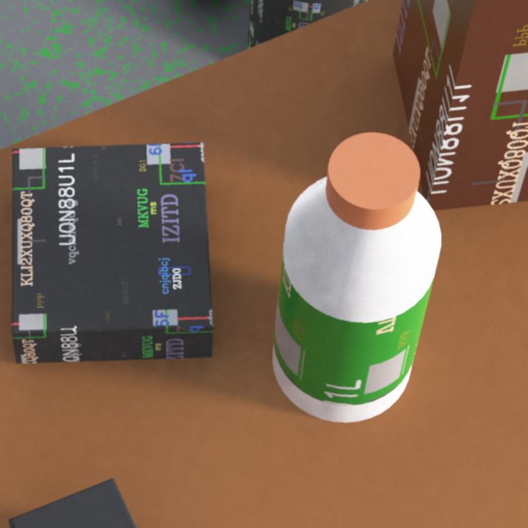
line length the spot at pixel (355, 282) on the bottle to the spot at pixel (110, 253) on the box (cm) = 12.7
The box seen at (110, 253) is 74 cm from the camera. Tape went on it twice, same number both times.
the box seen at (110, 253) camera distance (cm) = 74
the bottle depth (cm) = 64.4
